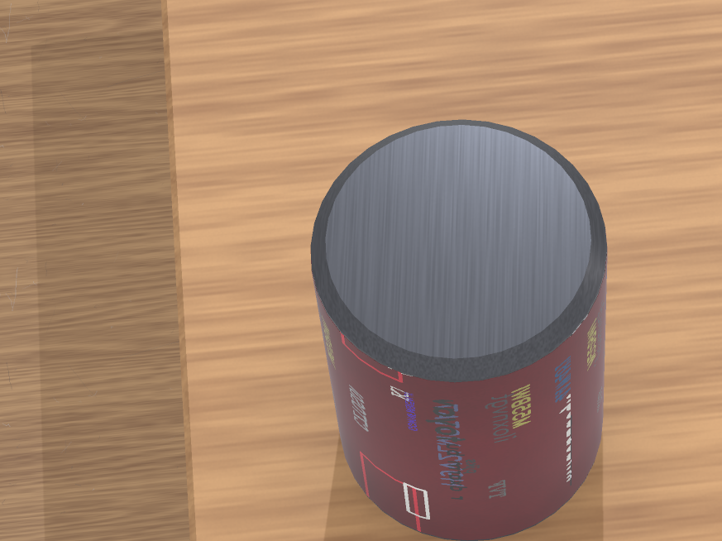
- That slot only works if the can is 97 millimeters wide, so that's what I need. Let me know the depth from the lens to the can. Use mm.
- approximately 684 millimeters
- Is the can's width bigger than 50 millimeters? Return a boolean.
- true
